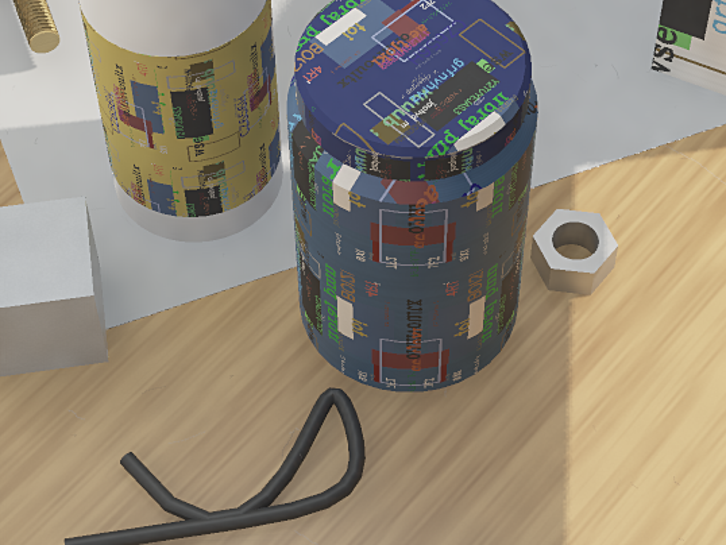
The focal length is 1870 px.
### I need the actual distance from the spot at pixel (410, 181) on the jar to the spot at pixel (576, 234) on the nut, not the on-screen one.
13.7 centimeters.

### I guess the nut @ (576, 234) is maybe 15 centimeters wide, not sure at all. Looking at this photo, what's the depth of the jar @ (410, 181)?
53.3 centimeters.

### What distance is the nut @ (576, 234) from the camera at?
65.7 centimeters.

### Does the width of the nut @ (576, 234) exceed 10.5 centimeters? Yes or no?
No.

